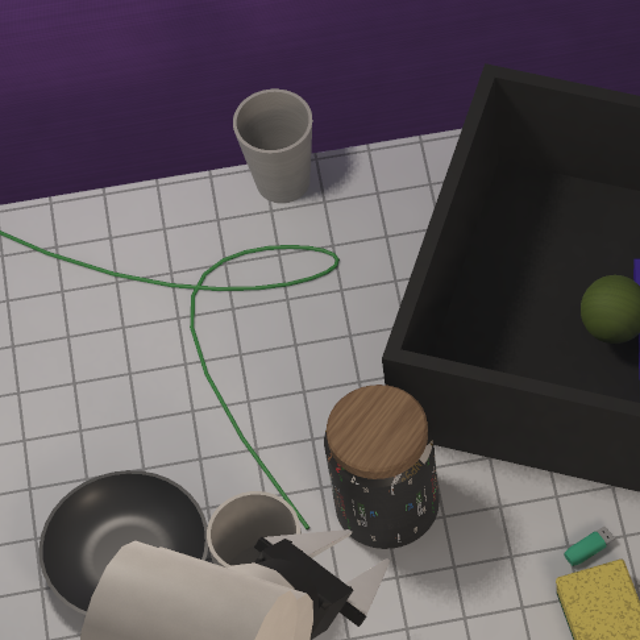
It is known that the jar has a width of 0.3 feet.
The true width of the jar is 0.3 feet.
